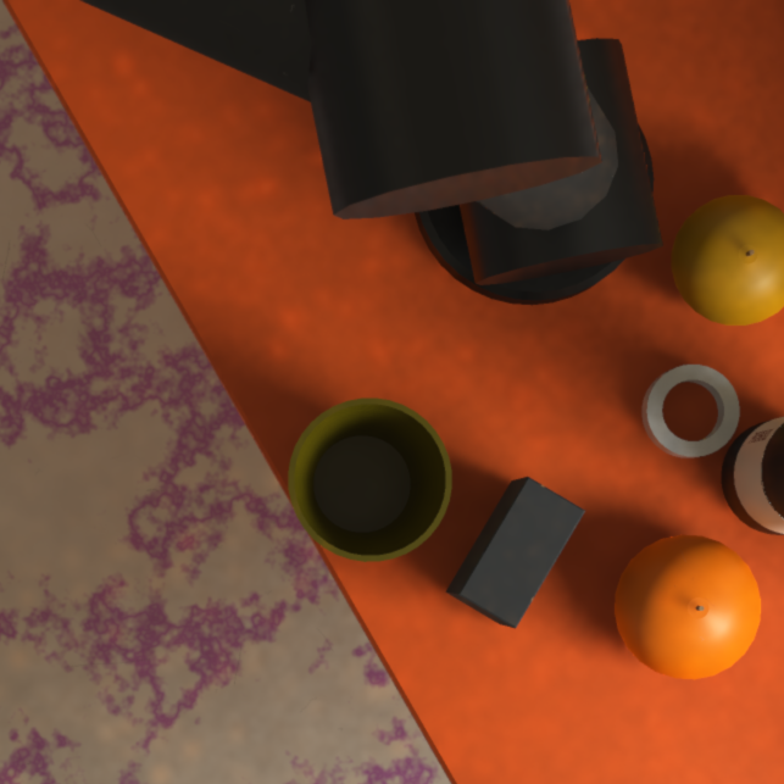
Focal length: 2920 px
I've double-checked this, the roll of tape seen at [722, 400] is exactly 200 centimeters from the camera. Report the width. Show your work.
Distance from the camera: about 200.0 cm, as given
Edges: (647, 433), (733, 390)
Span in the image = sqrt((733 - 647)^2 + (433 - 390)^2) = 96 px
True span = distance from the camera * span in the image / focal length = 200.0 * 96 / 2920 = 6.6 cm
